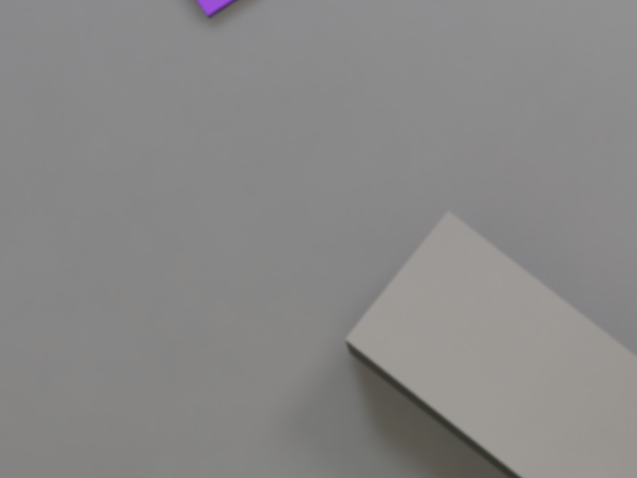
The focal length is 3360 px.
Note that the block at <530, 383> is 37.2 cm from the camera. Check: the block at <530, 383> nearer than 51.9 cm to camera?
Yes.

